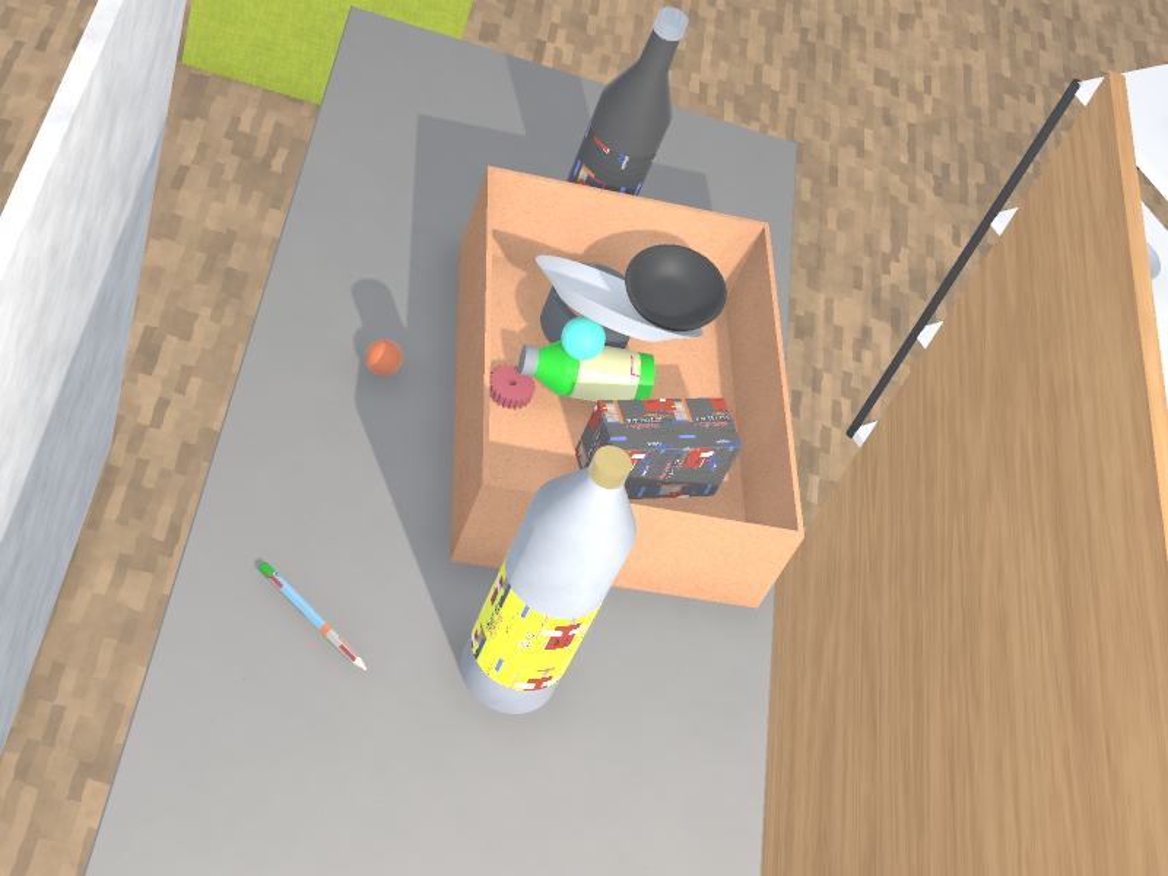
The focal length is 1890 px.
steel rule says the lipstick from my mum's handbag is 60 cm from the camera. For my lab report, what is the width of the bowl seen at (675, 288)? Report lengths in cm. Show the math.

Distance from the camera ~ 189.3 cm
Edges: (625, 287), (724, 287)
Apparent size = 724 - 625 = 99 px
Actual size = distance from the camera * apparent size / focal length = 189.3 * 99 / 1890 = 9.9 cm
